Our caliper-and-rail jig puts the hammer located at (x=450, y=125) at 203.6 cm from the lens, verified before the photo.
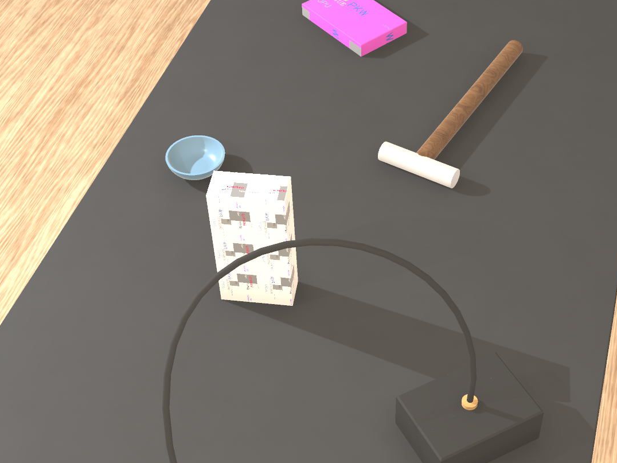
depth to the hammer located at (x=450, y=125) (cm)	203.6
